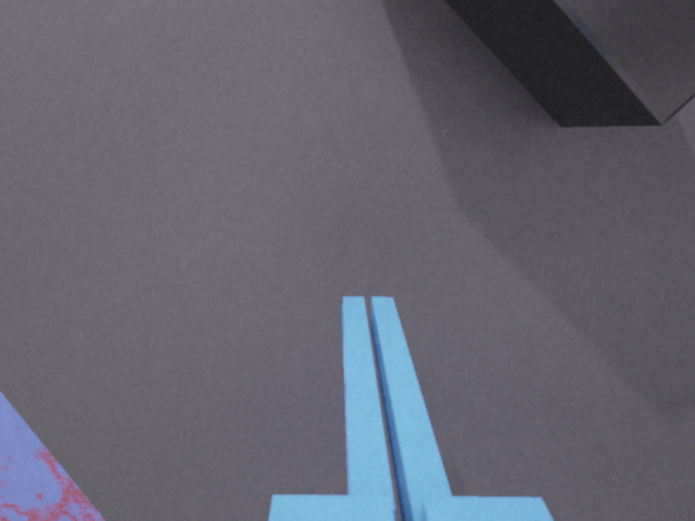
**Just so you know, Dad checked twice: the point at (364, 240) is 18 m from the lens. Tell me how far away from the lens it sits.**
Roughly 18.5 cm. The 18 m figure must have the wrong number or unit.

